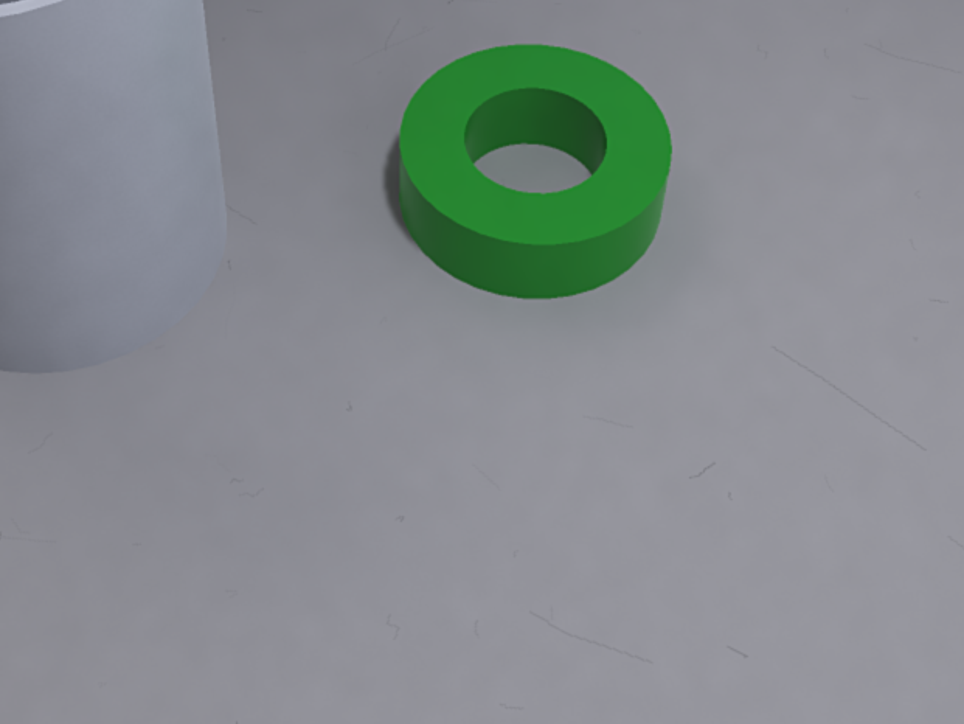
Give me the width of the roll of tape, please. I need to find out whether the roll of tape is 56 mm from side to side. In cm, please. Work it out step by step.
Depth ≈ 37.1 cm
Edge pixels: (400, 163), (666, 180)
Span in pixels = √((666 - 400)² + (180 - 163)²) = 267 px
Focal length ≈ 1690 px
True span = depth × span in pixels / focal length = 37.1 × 267 / 1690 = 5.9 cm
